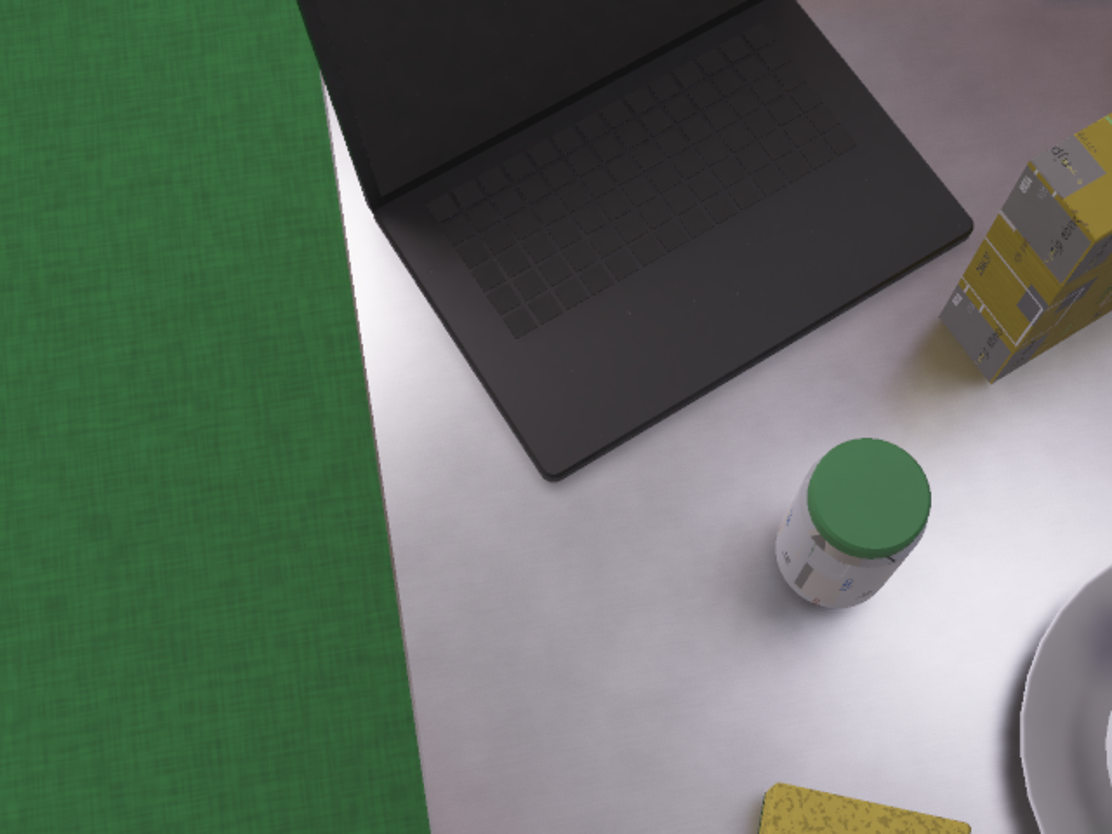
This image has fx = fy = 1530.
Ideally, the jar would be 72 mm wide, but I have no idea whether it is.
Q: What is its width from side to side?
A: 67 mm
